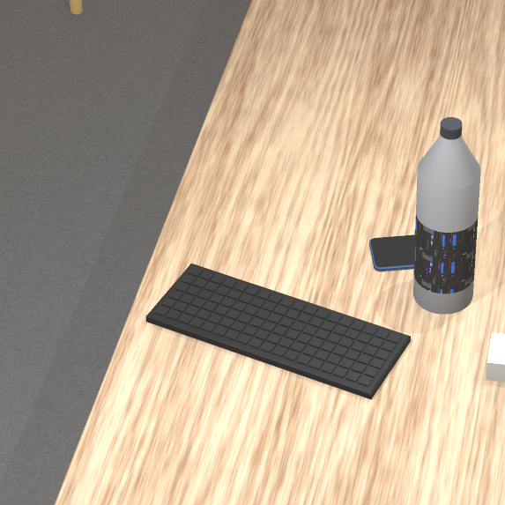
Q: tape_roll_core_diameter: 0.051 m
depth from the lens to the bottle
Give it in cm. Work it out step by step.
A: Real span ≈ 8.5 cm
Opposite edges: (416, 213), (477, 217)
Span in the image = √((477 - 416)² + (217 - 213)²) = 61 px
Focal length ≈ 1780 px
Depth = focal length × real span / span in the image = 1780 × 8.5 / 61 = 248.0 cm
